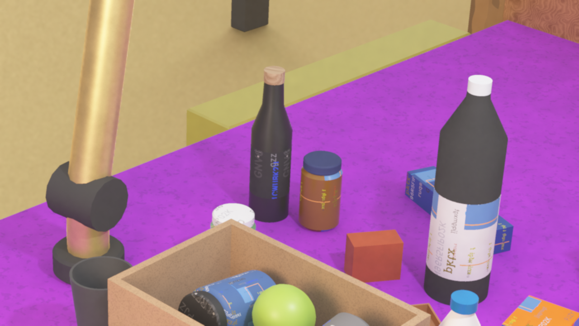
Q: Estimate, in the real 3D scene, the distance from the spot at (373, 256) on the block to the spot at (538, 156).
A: 0.52 metres
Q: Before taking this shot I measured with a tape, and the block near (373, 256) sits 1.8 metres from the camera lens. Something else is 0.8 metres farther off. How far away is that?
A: 2.6 metres
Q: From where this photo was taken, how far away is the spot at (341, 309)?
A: 1.52 metres
